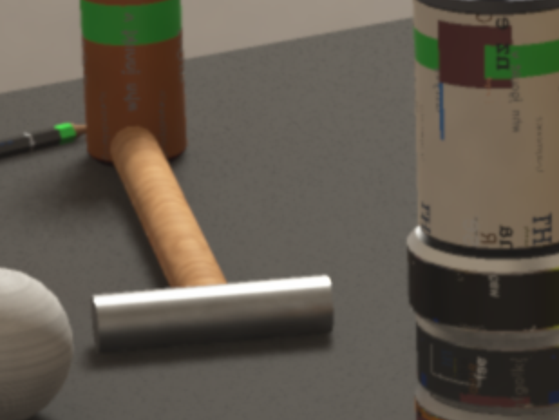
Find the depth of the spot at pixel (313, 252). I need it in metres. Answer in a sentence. It's about 2.17 m away.
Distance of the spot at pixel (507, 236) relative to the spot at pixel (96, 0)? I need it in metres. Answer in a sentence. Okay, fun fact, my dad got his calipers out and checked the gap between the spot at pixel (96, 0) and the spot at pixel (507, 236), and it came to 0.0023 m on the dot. 0.0023 m can't be right. It looks like about 0.51 m.
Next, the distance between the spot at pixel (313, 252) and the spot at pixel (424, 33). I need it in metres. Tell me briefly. Roughly 0.37 m.
